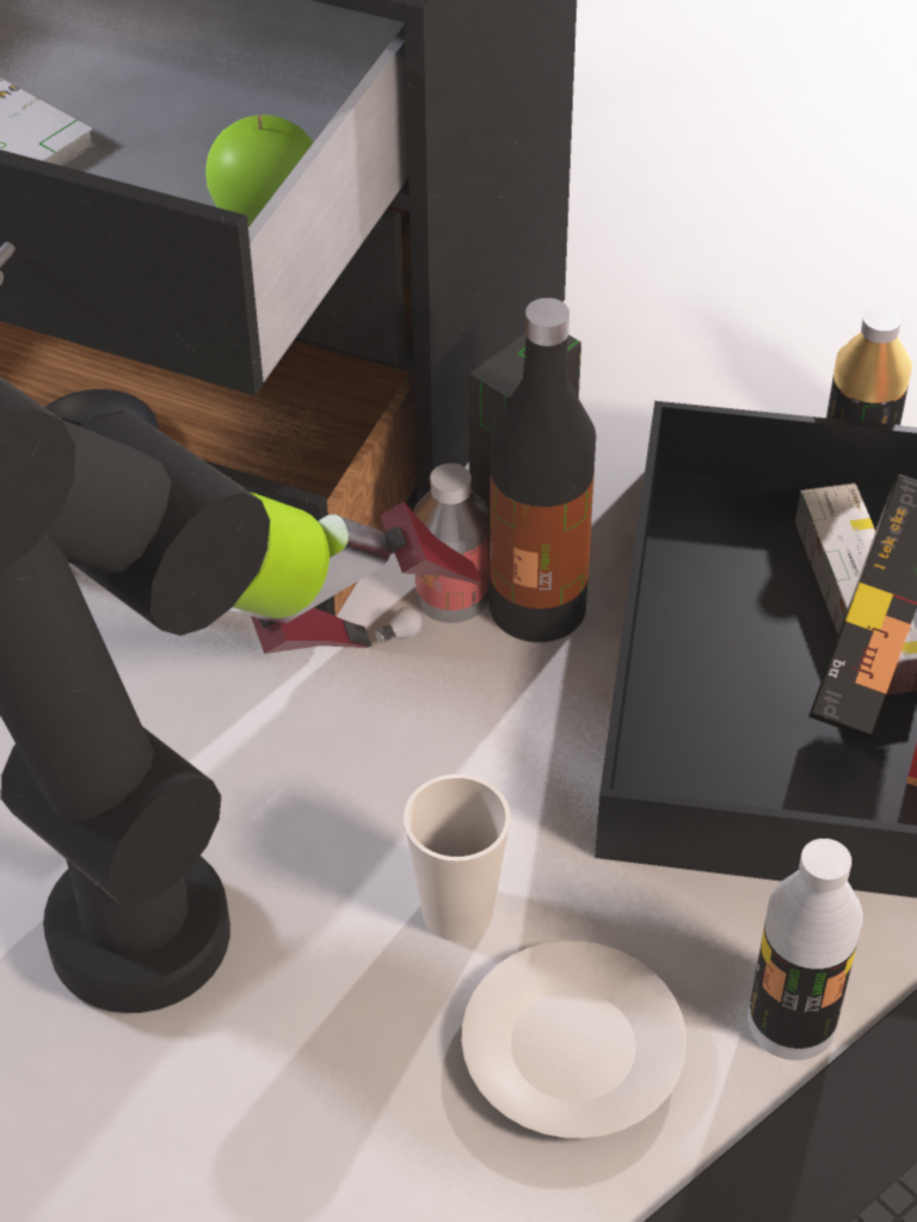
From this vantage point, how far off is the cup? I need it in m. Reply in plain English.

About 1.48 metres from the camera.

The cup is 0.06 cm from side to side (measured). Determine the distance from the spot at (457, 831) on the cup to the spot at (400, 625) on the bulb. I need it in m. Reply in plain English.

Looks like 0.23 metres.

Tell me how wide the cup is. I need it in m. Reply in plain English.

That 0.06 cm doesn't fit this picture. I'd estimate 0.06 metres.

